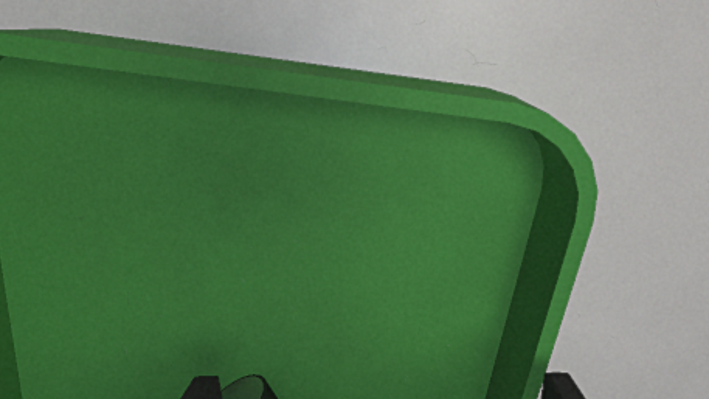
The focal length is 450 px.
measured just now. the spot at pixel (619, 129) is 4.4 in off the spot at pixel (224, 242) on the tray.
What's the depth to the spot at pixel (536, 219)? Approximately 4.7 in
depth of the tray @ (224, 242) Approximately 5 in
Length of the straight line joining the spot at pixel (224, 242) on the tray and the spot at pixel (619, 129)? 4.4 in
